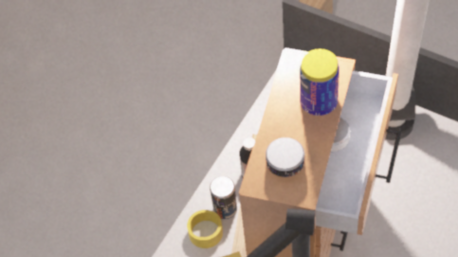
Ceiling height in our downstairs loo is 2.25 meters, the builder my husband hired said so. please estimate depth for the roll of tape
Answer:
2.56 meters
